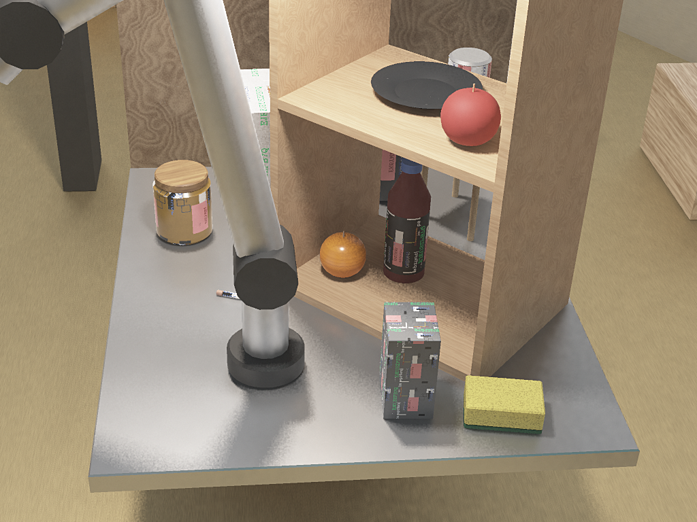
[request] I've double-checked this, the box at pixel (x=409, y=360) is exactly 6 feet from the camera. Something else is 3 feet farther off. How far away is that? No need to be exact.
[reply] 9 feet
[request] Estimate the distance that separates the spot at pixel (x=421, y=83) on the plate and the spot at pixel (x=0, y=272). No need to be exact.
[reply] 7 feet
